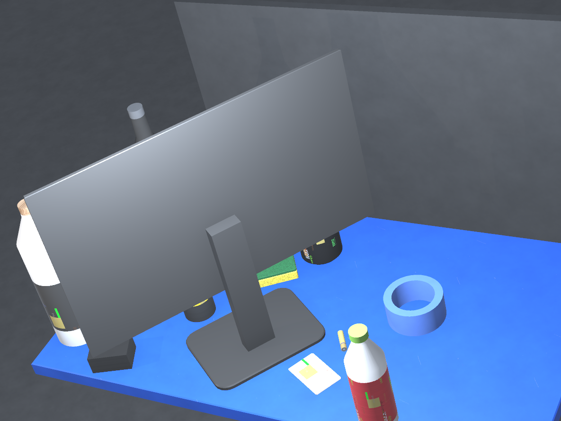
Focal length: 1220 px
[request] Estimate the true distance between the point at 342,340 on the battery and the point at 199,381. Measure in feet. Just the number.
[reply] 0.9
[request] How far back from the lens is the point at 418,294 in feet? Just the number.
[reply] 7.1
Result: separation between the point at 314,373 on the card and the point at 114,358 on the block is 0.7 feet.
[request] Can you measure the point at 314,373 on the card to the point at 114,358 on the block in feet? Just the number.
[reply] 0.7
